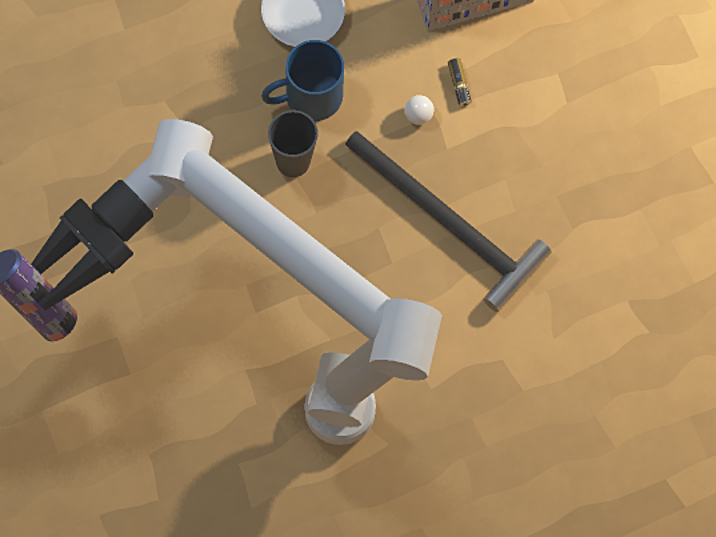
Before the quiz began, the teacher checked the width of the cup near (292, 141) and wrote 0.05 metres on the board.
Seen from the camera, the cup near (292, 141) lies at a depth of 2.97 metres.
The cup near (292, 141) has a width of 0.05 metres.
